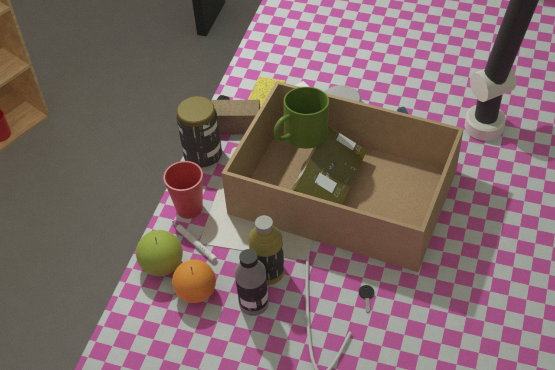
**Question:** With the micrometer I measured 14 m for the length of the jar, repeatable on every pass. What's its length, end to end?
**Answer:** I think there's been a mix-up: it looks like 14 centimetres, not 14 m.

